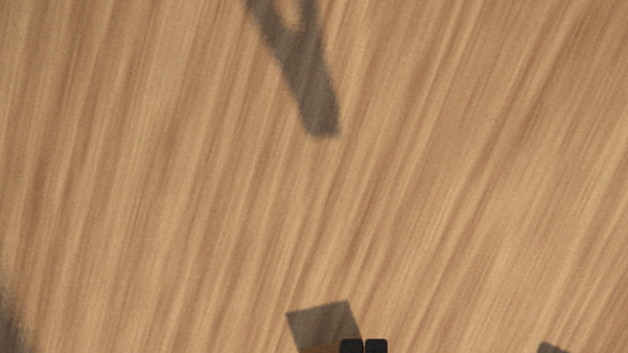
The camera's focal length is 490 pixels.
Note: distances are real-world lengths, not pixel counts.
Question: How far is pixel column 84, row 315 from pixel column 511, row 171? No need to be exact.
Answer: 10 inches

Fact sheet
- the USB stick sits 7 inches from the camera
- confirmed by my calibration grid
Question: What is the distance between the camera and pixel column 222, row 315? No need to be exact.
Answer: 11 inches

